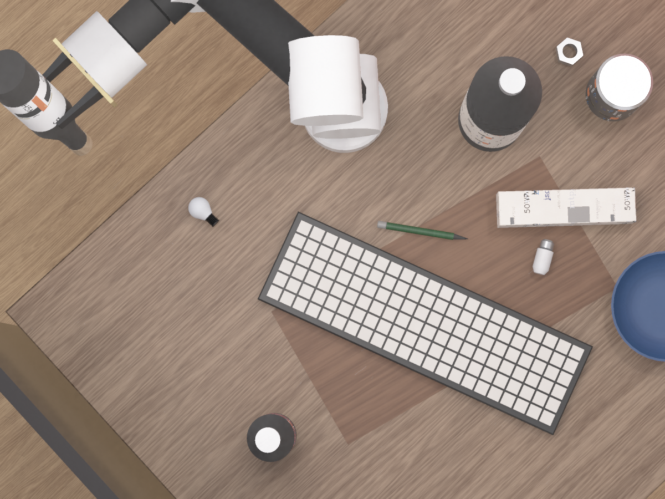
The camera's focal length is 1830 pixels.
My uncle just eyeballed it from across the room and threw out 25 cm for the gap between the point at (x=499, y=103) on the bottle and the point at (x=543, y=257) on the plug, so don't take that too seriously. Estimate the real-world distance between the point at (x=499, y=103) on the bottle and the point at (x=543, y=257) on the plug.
approx. 31 cm
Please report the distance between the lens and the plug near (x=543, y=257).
approx. 244 cm
